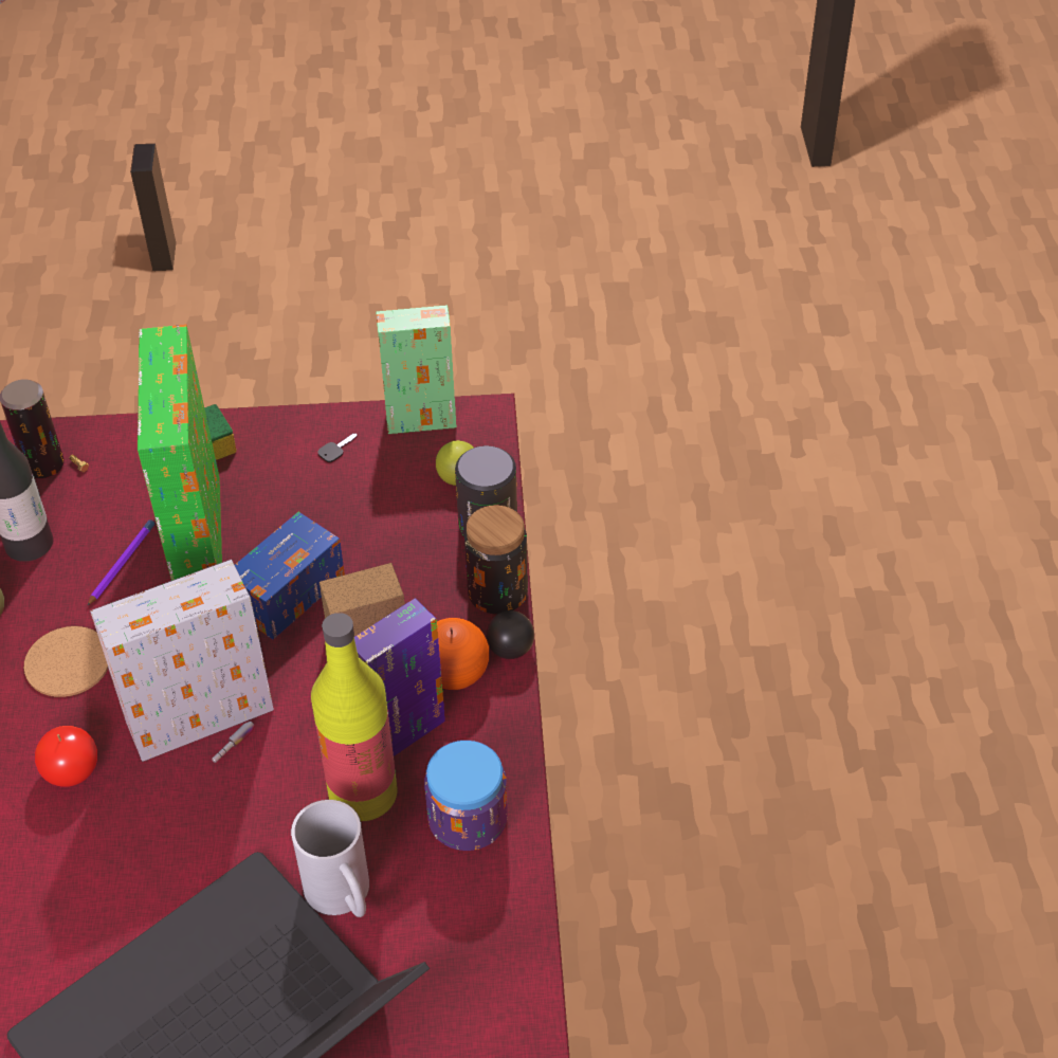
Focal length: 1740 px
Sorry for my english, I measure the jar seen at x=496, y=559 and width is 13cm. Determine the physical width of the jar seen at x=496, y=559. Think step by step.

Physical size = 13.0 cm (as stated)
There's nothing to calculate: the width is 13.0 cm.
